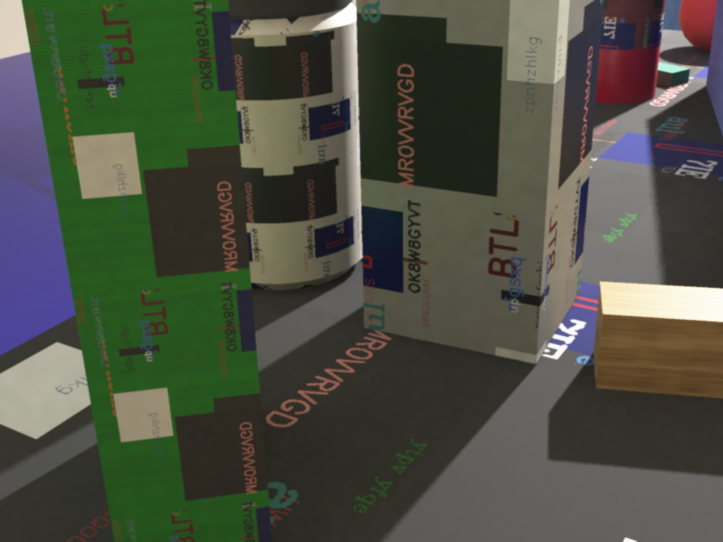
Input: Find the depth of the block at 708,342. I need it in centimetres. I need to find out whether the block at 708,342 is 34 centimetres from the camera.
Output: Roughly 33 cm.
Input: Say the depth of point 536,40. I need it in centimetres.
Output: 31.3 cm.
